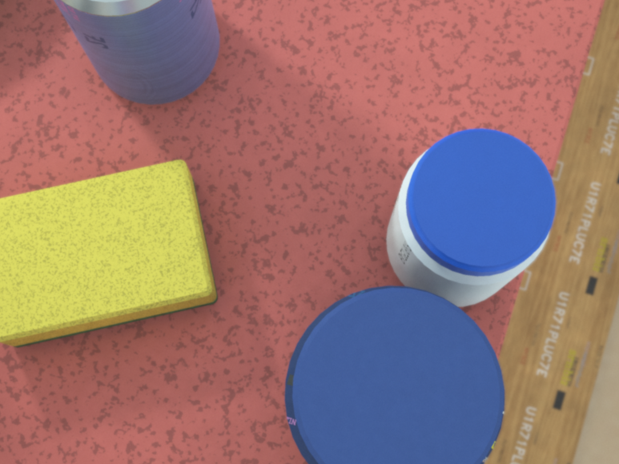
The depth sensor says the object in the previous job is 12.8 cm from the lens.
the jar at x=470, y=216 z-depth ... 41.9 cm.
